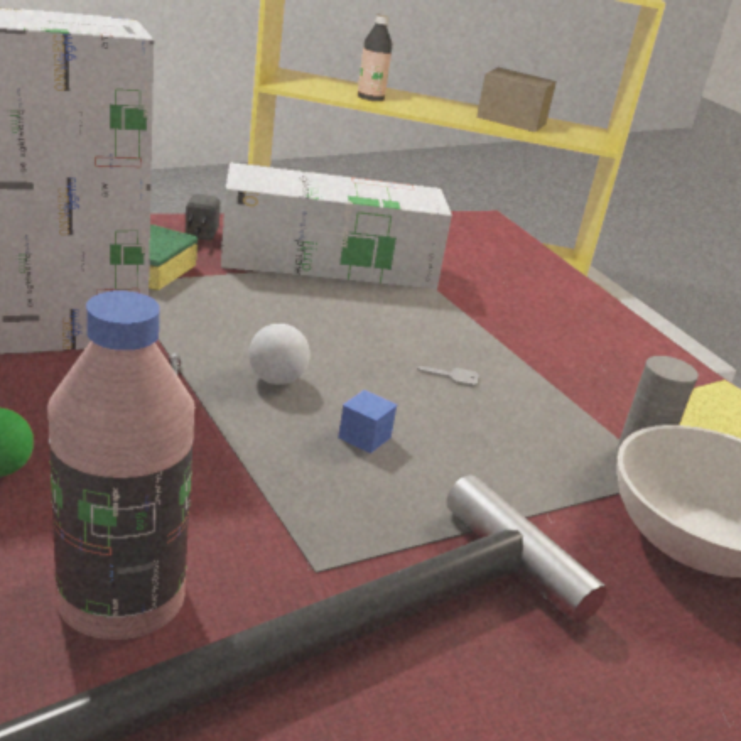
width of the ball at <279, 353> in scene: 4.2 cm
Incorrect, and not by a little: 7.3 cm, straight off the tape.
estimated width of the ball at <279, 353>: 7.3 cm
